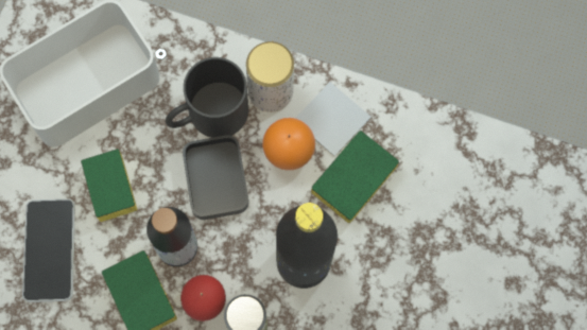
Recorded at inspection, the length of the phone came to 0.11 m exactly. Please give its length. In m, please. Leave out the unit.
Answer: 0.11
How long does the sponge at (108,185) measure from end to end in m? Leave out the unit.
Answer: 0.07
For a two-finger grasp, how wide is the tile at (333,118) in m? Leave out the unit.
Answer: 0.06
